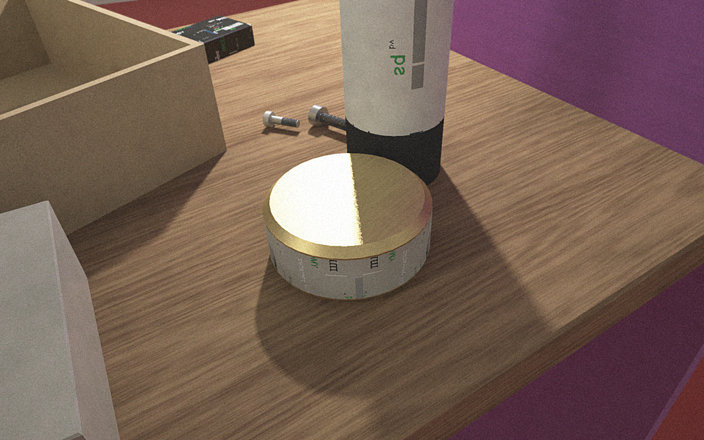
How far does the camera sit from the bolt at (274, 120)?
38.3 centimetres
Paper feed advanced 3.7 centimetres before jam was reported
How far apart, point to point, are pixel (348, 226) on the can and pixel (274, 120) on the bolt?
16.9 centimetres
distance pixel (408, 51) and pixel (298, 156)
12.1 centimetres
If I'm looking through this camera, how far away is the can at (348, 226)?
24.2 centimetres
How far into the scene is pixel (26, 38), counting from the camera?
47.1 centimetres
